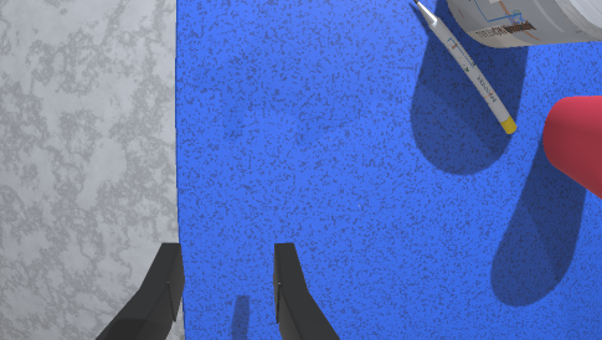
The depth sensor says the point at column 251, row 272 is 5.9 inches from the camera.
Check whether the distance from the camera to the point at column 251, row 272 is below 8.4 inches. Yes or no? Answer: Yes
